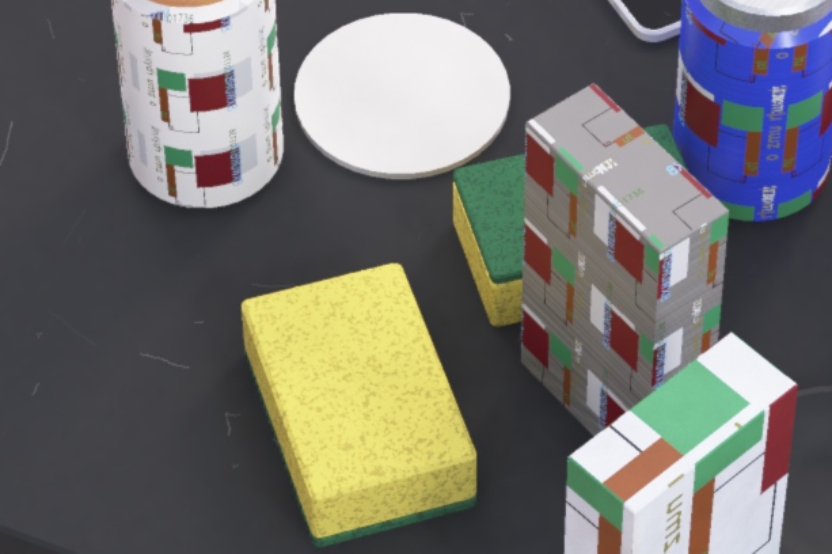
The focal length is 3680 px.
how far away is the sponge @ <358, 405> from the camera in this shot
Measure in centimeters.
159 cm
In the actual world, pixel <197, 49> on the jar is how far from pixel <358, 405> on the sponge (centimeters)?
17 cm
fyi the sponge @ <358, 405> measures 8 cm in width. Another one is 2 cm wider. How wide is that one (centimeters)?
10 cm
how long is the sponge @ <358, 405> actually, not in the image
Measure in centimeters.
12 cm
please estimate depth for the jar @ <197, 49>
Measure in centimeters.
164 cm
